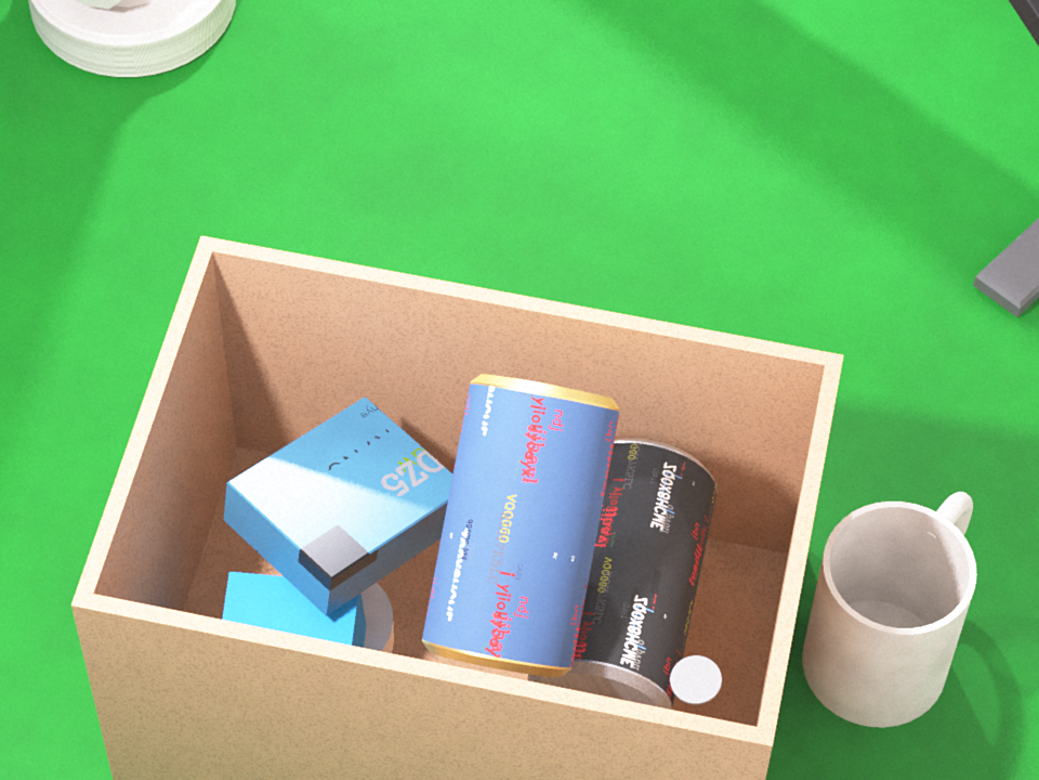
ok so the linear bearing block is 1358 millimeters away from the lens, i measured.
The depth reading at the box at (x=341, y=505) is 1257 millimeters.
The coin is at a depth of 1216 millimeters.
